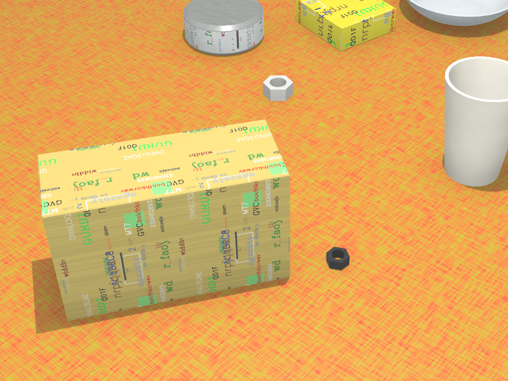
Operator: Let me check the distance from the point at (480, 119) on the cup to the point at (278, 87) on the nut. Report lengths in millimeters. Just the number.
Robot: 225
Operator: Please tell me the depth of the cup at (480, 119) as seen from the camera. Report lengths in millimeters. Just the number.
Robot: 690
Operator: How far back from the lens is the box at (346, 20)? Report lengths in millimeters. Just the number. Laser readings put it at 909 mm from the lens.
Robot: 909
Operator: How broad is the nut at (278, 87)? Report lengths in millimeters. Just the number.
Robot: 29
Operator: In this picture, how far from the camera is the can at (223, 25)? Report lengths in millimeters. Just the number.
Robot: 884
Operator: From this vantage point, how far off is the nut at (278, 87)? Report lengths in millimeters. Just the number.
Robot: 835
